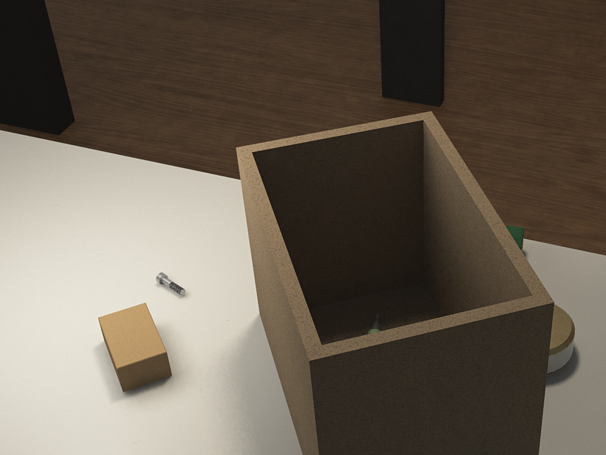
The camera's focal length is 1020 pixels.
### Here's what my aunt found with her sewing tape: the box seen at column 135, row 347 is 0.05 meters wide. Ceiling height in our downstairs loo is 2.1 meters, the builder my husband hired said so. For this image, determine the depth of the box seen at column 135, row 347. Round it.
0.99 meters.

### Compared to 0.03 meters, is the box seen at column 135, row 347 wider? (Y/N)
Y.

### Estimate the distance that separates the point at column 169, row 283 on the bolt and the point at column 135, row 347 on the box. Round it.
0.12 meters.

